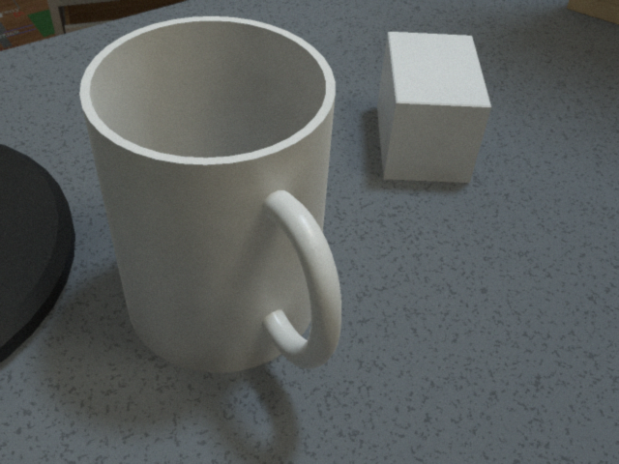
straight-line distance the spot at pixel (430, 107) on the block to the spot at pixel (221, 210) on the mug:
0.154m
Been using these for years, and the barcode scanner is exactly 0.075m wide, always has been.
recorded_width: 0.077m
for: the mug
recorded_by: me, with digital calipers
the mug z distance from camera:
0.222m
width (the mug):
0.077m
